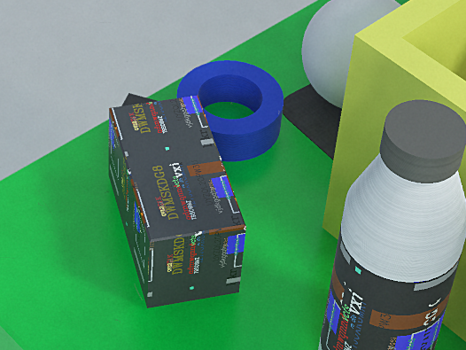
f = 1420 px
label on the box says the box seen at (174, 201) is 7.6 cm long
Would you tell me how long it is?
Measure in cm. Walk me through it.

Real size = 7.6 cm (given)
Answer: 7.6 cm
